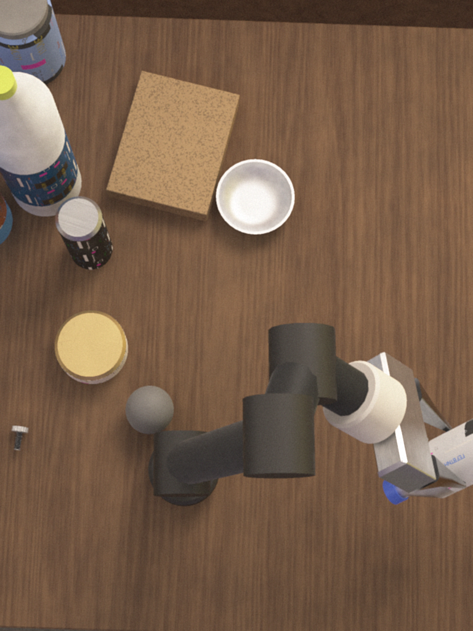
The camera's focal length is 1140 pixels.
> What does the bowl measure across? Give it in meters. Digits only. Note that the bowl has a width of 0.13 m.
0.13
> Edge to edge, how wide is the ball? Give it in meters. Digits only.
0.08
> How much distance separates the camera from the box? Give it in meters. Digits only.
1.92
